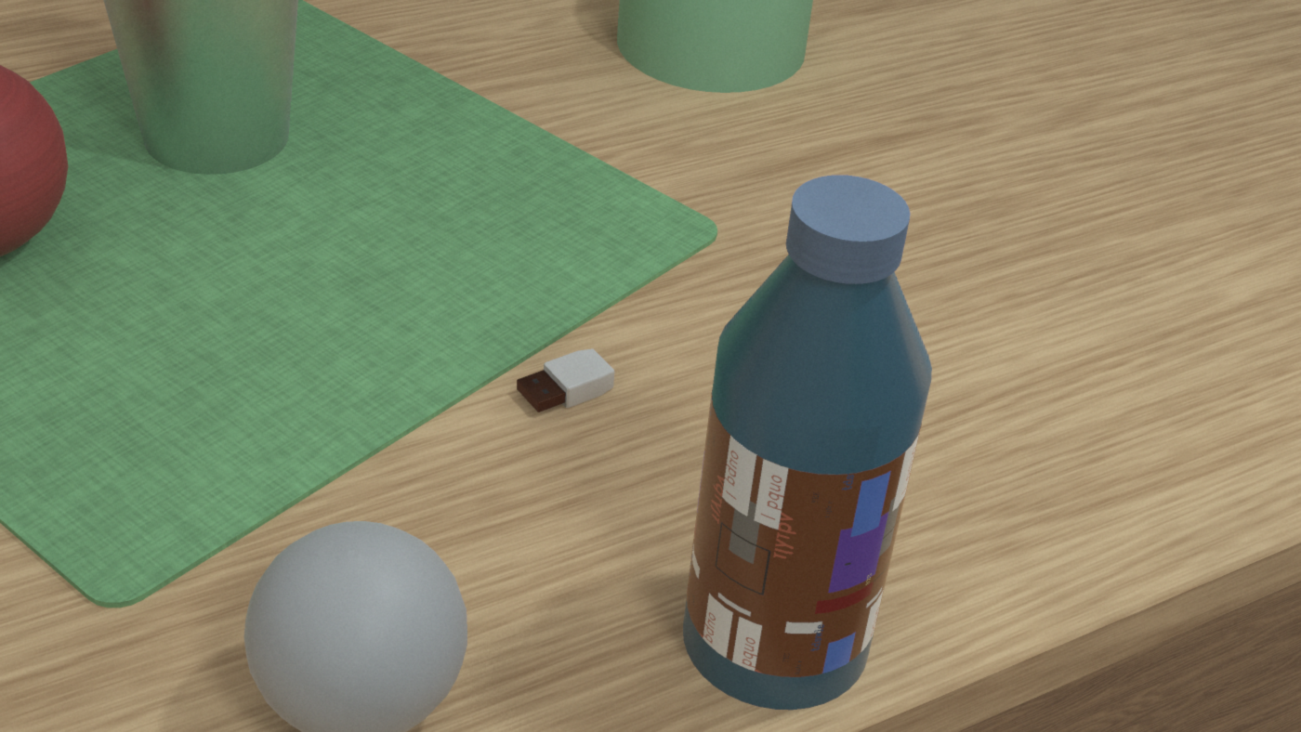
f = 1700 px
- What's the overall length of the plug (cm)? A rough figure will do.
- 3 centimeters
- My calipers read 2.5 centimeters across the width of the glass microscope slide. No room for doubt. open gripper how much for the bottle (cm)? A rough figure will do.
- 6 centimeters
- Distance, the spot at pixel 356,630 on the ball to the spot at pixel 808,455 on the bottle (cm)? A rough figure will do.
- 13 centimeters
